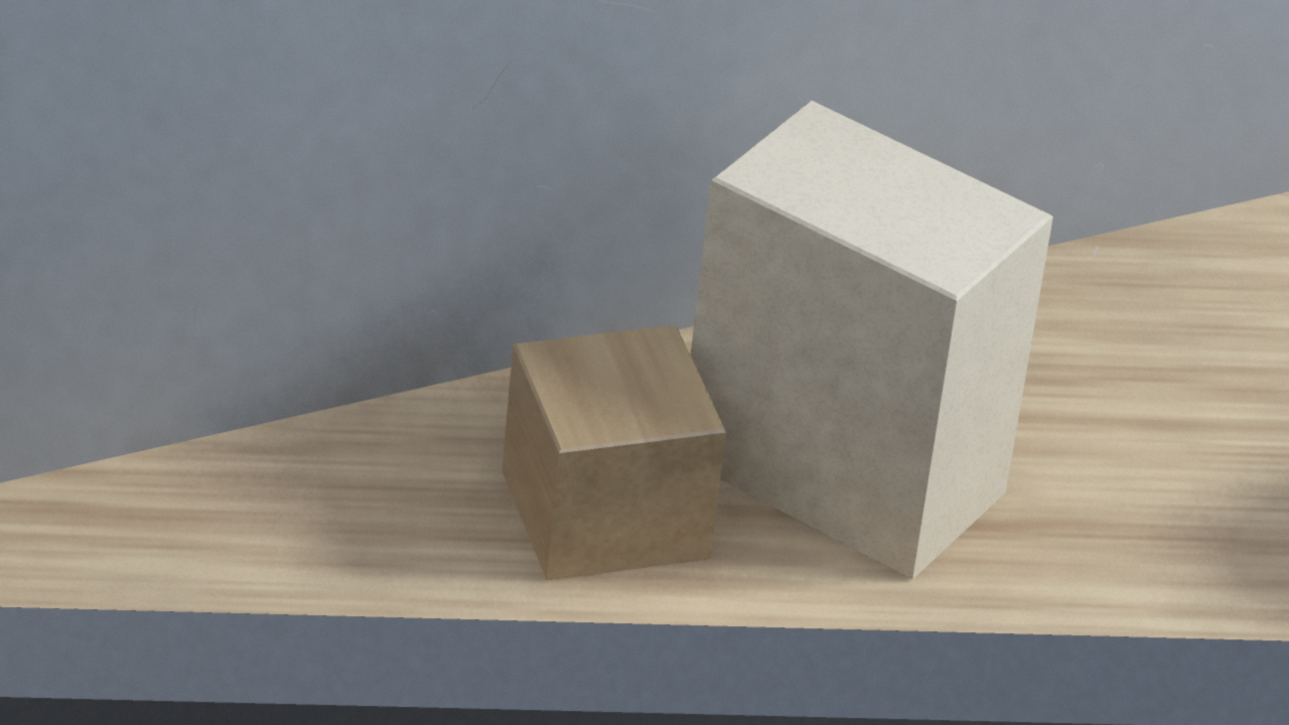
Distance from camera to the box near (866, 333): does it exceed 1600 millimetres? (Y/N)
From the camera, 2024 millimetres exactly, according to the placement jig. Y.
